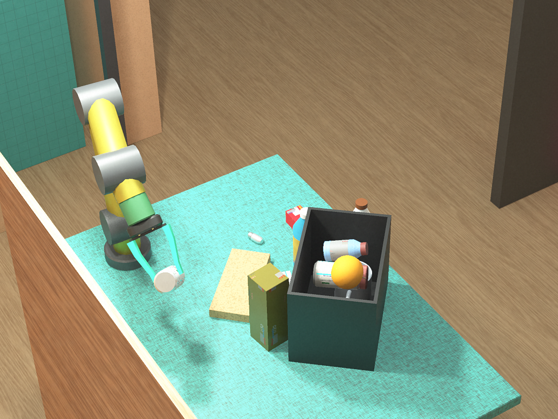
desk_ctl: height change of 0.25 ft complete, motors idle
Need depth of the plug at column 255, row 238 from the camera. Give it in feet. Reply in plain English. About 10.7 ft from the camera.
